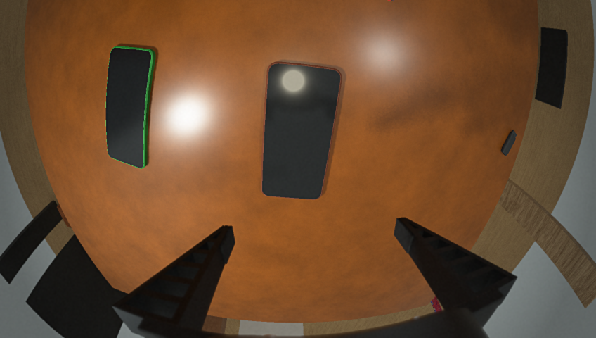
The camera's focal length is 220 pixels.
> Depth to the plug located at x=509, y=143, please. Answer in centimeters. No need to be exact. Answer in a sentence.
That's 23 cm.
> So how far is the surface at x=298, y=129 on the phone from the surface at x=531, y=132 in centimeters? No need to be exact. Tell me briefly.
Roughly 241 cm in a straight line.
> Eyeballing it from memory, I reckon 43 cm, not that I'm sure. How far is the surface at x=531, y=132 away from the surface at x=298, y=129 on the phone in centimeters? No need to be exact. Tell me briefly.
241 cm
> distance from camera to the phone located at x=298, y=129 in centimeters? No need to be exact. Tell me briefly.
About 22 cm from the camera.
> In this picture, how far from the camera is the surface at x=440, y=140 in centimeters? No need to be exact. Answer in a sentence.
It's about 23 cm away.
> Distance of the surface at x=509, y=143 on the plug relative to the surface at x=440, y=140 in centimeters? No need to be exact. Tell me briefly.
Roughly 16 cm.
